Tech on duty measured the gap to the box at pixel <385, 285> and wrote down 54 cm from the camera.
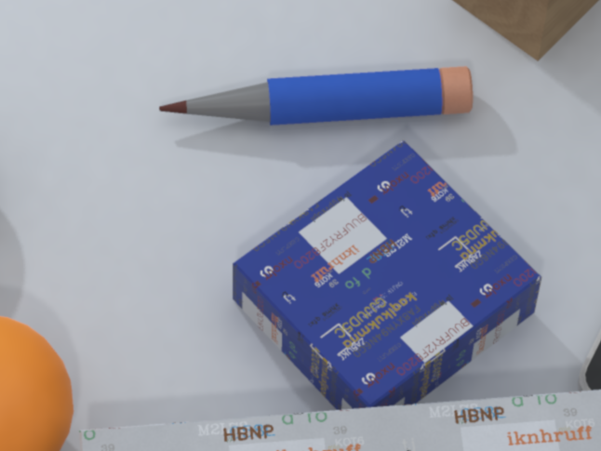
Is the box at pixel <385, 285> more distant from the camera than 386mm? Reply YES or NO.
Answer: YES.
